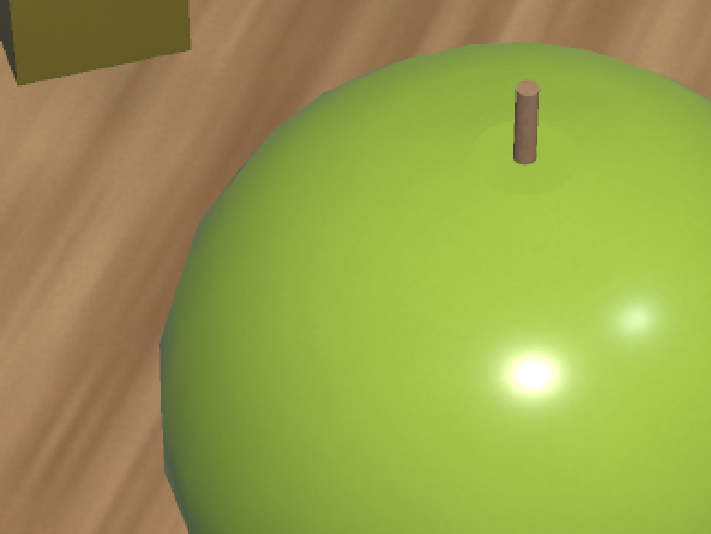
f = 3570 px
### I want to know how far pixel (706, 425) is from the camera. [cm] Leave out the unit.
37.8

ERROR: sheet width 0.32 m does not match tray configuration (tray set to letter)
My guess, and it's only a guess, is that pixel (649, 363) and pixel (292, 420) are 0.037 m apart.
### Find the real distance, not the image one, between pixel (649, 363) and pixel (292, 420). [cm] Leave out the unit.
3.9

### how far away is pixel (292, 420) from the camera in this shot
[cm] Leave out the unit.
38.1

